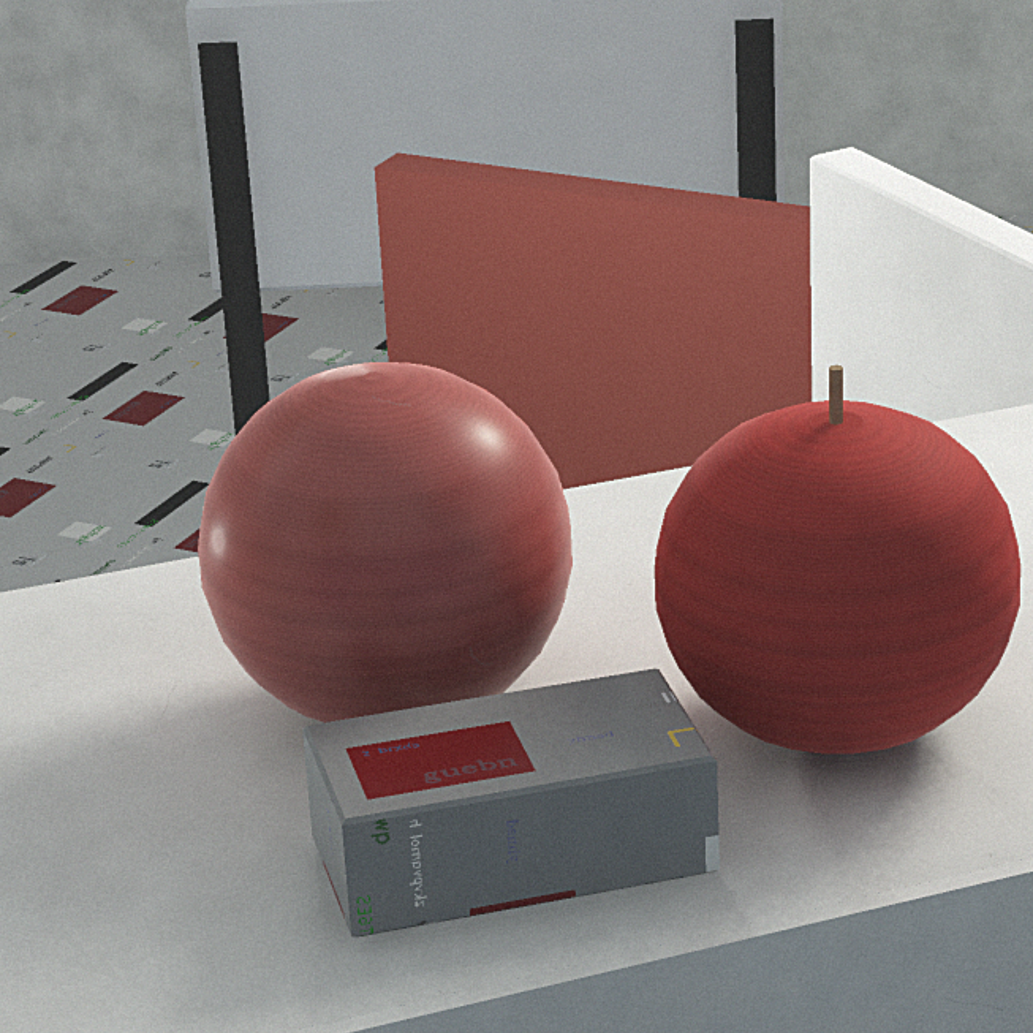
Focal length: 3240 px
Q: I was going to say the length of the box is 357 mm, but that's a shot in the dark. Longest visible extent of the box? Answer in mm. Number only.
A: 69
